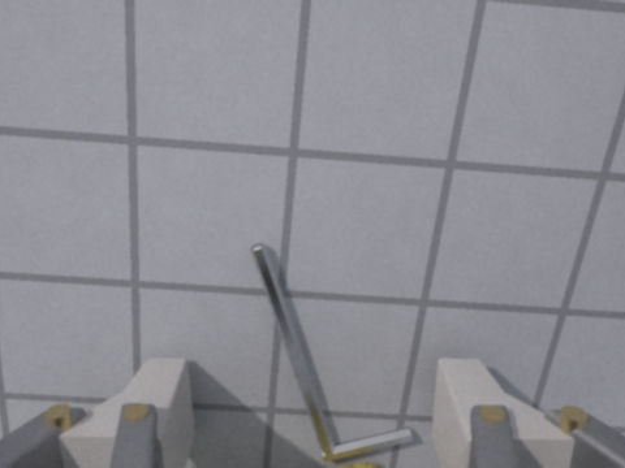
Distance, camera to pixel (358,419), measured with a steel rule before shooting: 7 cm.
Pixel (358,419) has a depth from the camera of 7 cm.
